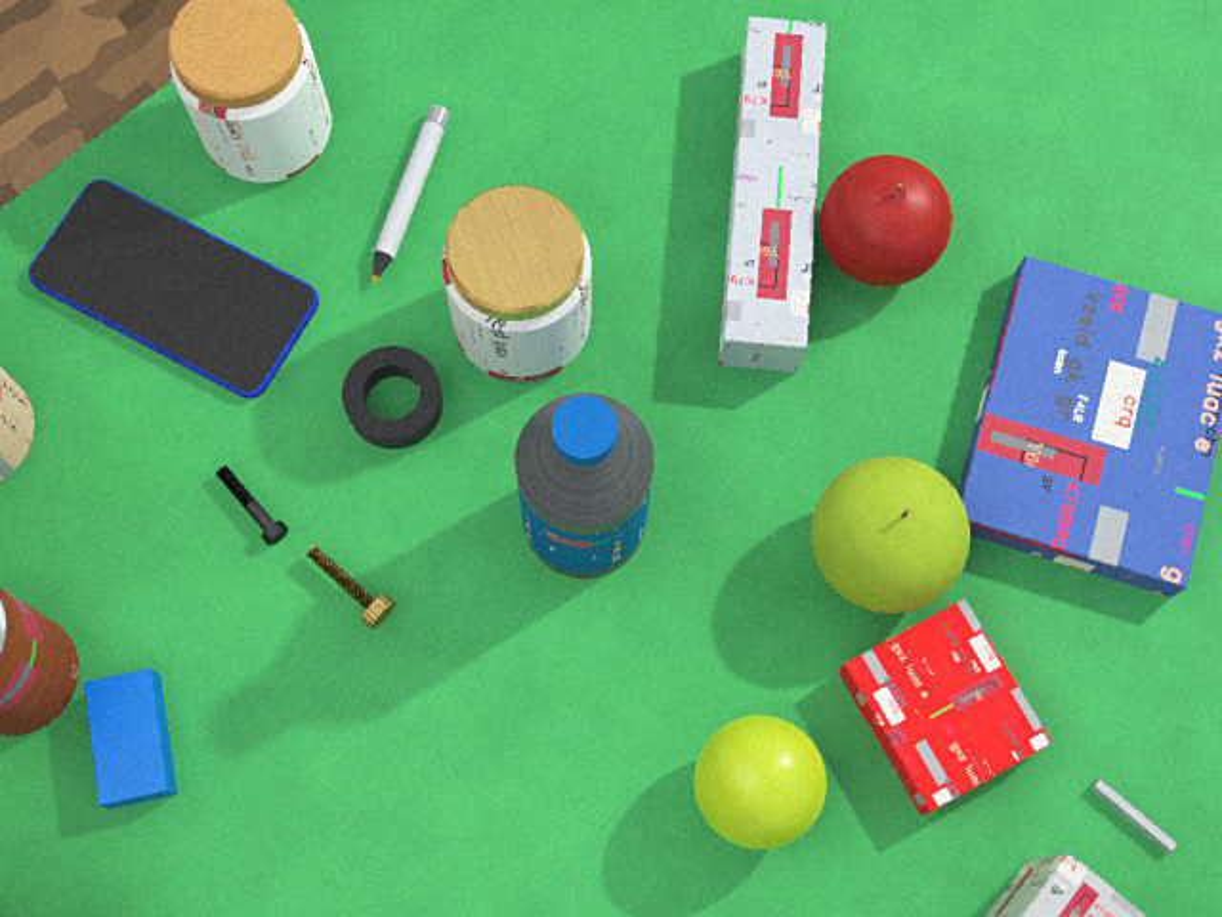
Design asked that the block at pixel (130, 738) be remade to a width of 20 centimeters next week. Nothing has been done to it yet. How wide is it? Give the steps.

Depth ≈ 82.8 cm
Opposite edges: (92, 744), (166, 733)
Size in pixels = sqrt((166 - 92)^2 + (744 - 733)^2) = 75 px
Focal length ≈ 1610 px
True size = depth * size in pixels / focal length = 82.8 * 75 / 1610 = 3.9 cm
